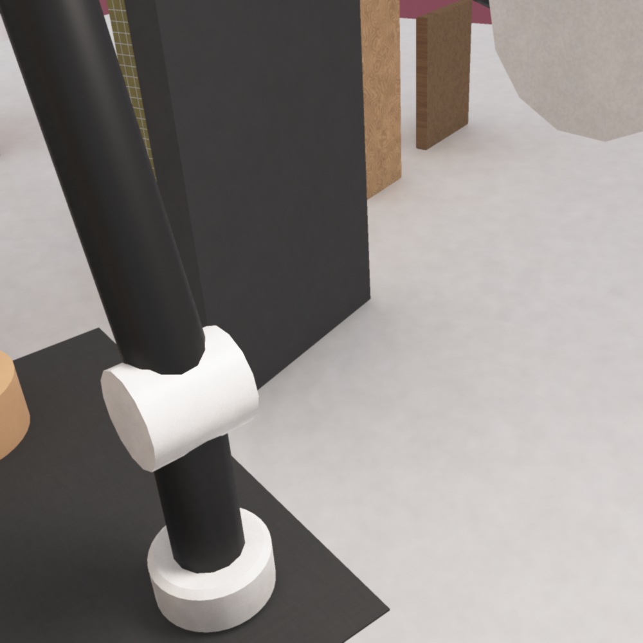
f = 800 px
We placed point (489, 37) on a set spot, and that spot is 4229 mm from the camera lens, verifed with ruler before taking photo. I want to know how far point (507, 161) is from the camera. 2692 mm
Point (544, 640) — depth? 1121 mm
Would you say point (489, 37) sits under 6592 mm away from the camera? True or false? true
